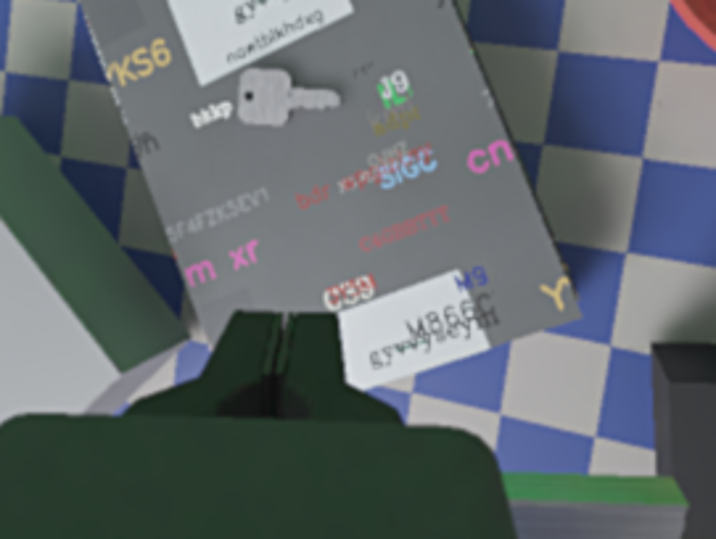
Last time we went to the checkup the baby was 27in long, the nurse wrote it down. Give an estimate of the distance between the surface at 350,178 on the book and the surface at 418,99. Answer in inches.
about 1.5in
